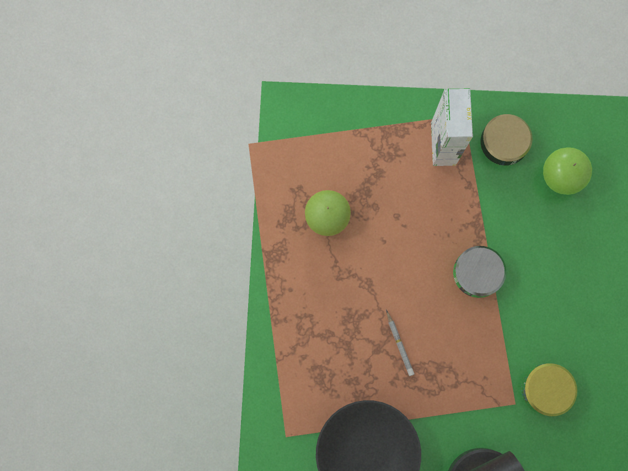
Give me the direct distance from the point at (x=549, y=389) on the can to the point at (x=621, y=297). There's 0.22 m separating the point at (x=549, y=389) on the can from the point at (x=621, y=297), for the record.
0.22 m

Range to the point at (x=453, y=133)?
about 1.34 m

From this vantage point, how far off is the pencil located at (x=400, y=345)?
about 1.45 m

